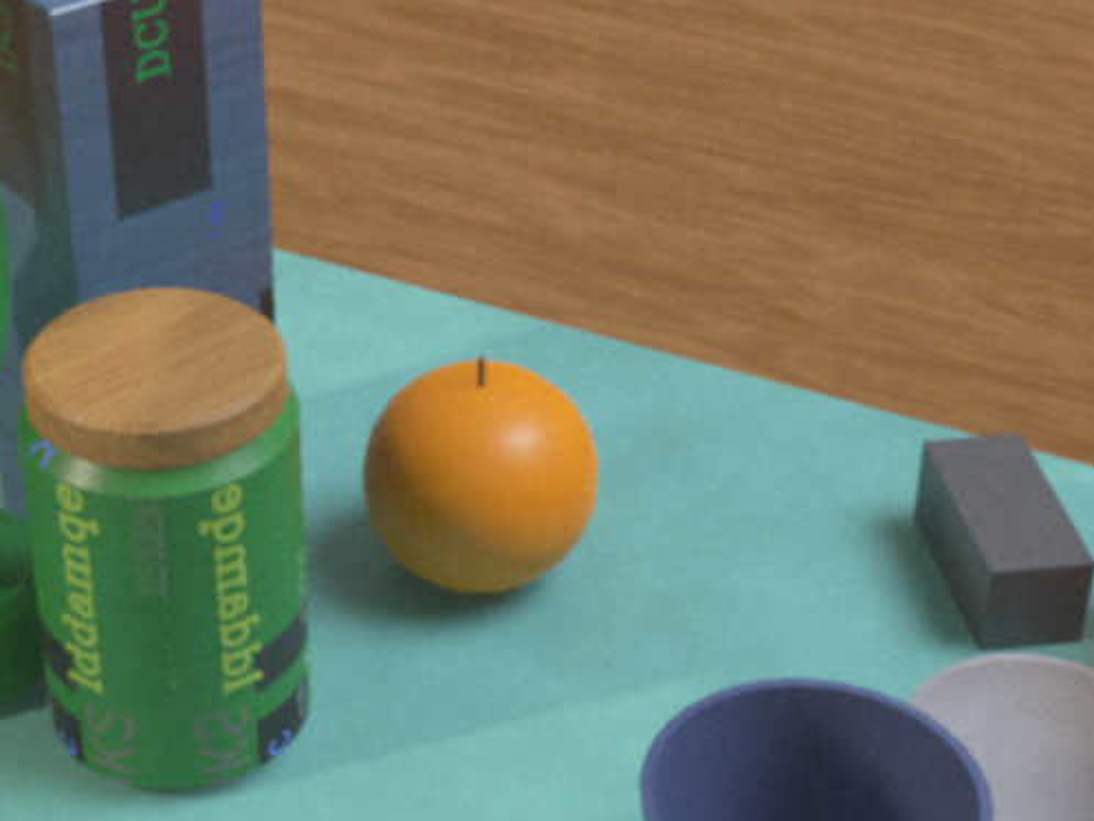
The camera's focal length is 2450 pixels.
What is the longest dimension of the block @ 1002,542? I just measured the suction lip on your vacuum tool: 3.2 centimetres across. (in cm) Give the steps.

Distance from the camera ≈ 77.8 cm
Opposite edges: (954, 439), (1055, 644)
Apparent size = √((1055 - 954)² + (644 - 439)²) = 229 px
Actual size = distance from the camera × apparent size / focal length = 77.8 × 229 / 2450 = 7.3 cm
